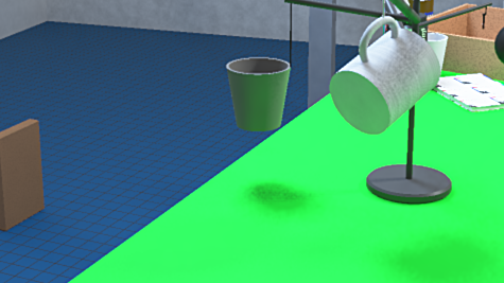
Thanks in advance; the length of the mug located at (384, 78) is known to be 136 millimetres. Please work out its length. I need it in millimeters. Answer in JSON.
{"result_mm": 136}
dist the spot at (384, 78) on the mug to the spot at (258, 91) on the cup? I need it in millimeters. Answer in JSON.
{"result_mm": 222}
